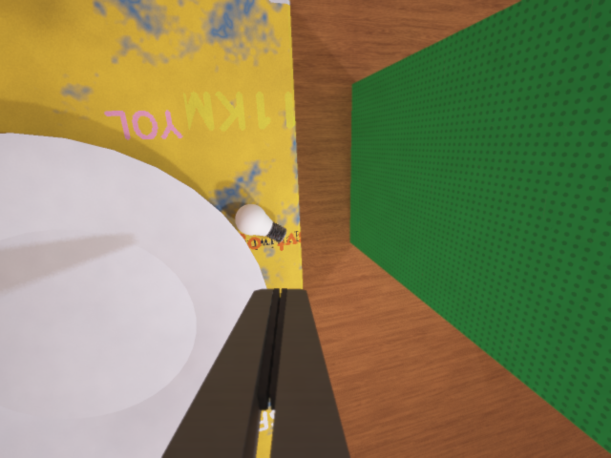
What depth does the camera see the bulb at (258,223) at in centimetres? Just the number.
17.7

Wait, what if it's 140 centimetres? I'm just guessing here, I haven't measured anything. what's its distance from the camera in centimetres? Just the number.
17.7

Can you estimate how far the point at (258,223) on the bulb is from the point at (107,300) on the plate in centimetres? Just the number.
11.4

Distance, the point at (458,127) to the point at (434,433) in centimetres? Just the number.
174.7

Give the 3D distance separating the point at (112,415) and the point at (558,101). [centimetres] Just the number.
56.3

